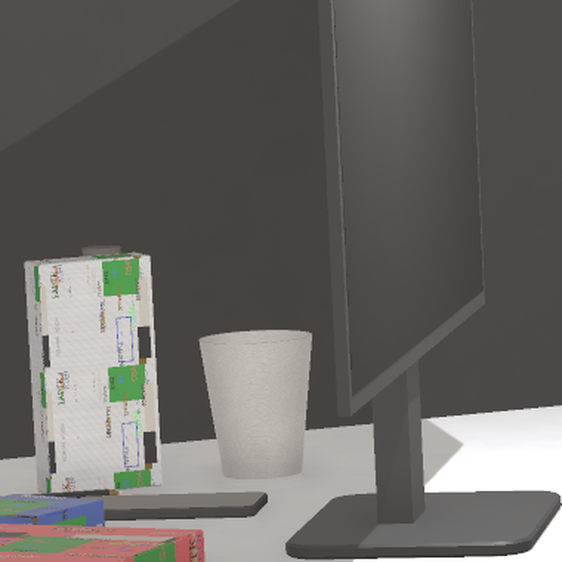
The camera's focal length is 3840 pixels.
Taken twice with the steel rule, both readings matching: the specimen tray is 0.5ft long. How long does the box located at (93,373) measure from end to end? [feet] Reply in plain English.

around 0.6ft

